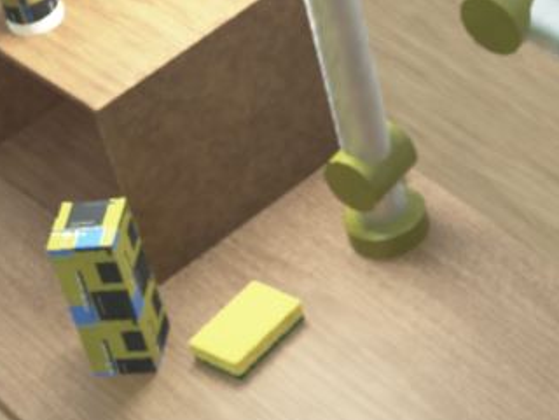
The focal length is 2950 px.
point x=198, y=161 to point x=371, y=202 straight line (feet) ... 0.7
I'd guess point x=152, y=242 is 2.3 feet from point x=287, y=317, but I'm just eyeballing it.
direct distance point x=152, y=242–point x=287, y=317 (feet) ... 0.6
